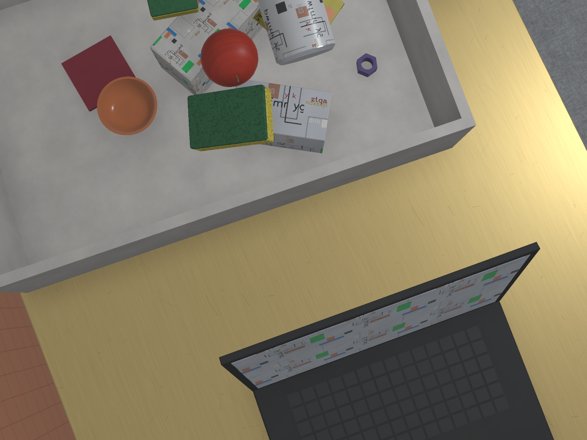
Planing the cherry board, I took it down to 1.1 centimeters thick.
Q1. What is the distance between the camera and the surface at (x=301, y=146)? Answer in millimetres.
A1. 869 millimetres.

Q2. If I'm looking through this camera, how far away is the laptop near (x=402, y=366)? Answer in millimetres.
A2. 850 millimetres.

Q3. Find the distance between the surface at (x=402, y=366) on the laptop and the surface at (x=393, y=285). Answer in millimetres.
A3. 105 millimetres.

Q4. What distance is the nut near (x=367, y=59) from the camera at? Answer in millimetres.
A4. 899 millimetres.

